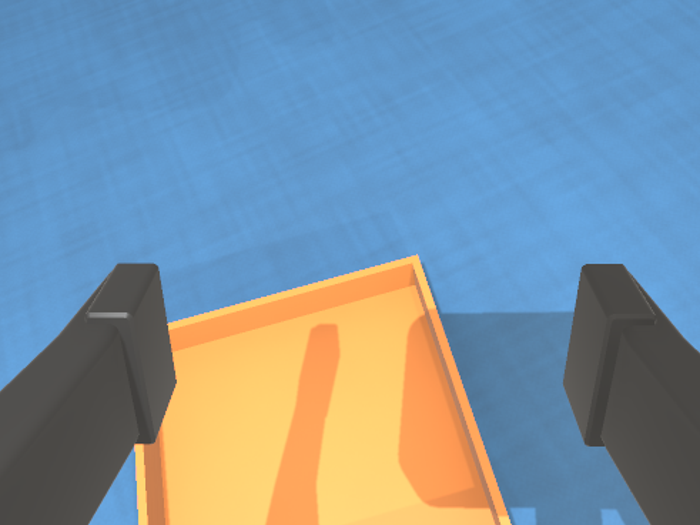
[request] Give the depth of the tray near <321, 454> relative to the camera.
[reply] 22.4 centimeters
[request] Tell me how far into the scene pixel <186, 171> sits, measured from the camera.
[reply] 29.7 centimeters
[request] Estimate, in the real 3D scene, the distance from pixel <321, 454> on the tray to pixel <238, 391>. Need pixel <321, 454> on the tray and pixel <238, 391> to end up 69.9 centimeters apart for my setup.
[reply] 3.6 centimeters
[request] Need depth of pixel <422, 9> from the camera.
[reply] 33.1 centimeters
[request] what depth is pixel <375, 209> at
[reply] 27.3 centimeters
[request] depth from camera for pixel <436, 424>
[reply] 22.4 centimeters
